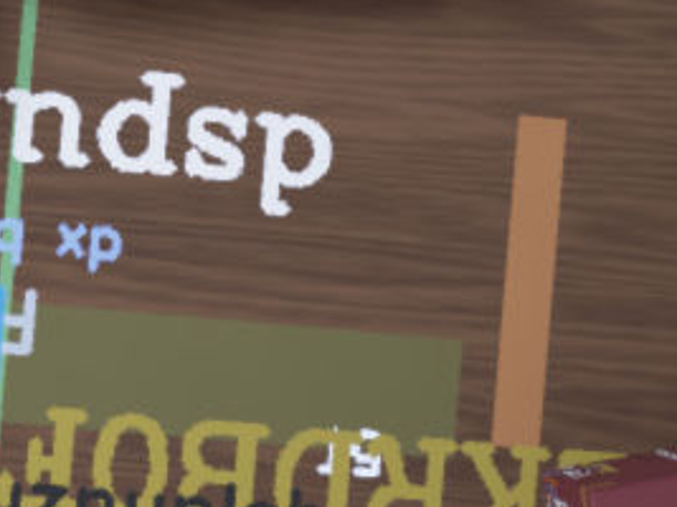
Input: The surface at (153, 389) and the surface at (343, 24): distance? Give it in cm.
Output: 9.7 centimeters
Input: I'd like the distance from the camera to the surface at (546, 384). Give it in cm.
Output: 33.4 centimeters
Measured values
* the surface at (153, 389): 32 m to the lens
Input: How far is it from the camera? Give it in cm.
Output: About 31.7 centimeters, going by the photo. Is 32 m a typo?
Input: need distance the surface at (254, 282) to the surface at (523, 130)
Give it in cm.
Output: 7.4 centimeters
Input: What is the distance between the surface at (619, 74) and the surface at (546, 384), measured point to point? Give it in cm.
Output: 7.6 centimeters
